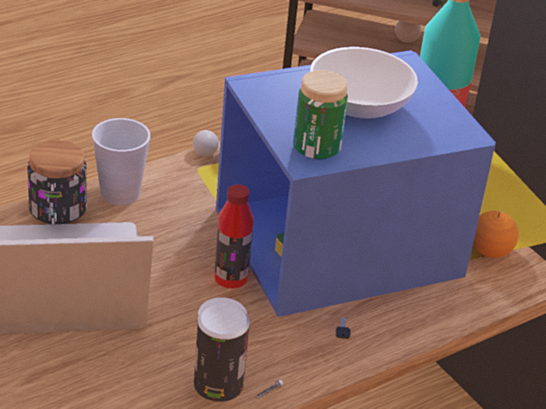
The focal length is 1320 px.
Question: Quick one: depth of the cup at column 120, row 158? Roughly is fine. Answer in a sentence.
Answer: The range from the camera to the cup at column 120, row 158 is 2 metres.

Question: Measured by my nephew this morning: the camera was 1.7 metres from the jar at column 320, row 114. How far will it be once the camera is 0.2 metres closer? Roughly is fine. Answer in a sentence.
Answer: Going by the figure you gave, it's 1.5 metres.

